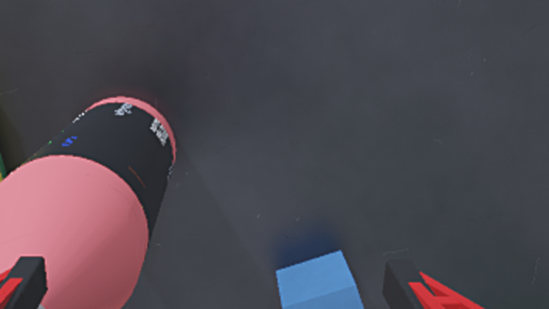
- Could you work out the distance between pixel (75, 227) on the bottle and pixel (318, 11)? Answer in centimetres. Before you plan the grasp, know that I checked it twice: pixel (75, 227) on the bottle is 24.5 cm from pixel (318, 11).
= 24.5
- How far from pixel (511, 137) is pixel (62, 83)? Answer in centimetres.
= 32.9
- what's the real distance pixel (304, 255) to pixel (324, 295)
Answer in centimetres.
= 5.4
